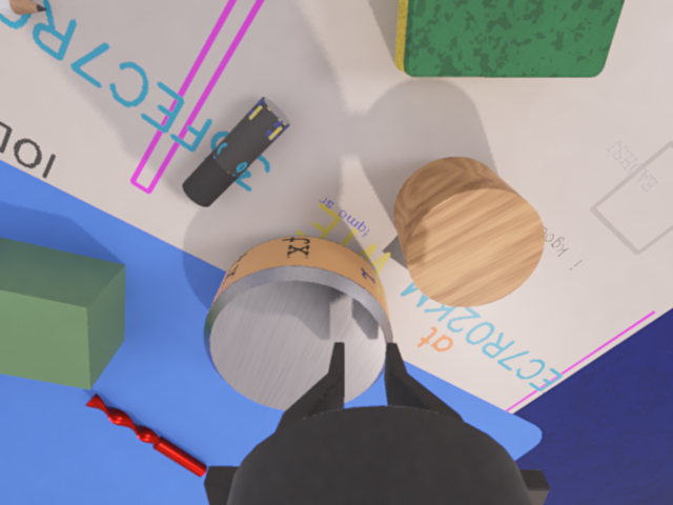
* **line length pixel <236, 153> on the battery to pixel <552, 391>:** 51.5 inches
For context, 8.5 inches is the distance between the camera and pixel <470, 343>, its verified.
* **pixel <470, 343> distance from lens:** 8.5 inches
